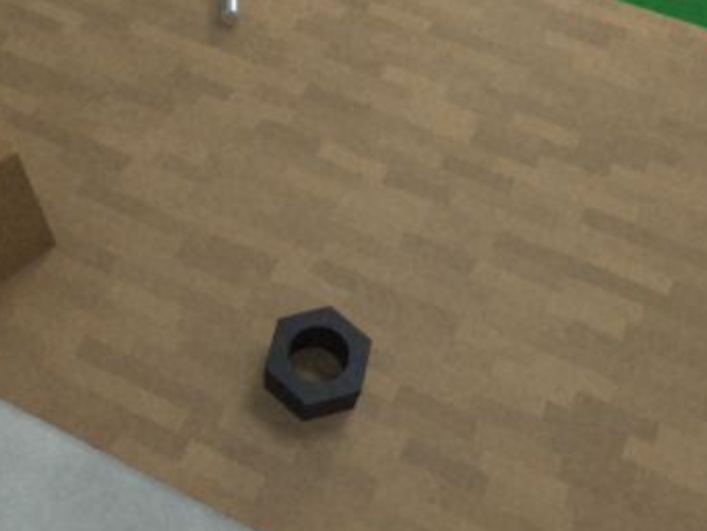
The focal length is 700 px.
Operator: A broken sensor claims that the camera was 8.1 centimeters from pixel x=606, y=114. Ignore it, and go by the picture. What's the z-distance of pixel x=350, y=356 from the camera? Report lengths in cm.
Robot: The depth is 23 cm.
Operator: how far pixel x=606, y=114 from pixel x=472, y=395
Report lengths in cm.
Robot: It's about 14.6 cm.
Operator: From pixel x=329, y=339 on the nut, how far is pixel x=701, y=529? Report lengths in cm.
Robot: It's about 13.2 cm.
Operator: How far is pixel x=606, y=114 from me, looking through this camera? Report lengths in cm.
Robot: 32.6 cm or so.
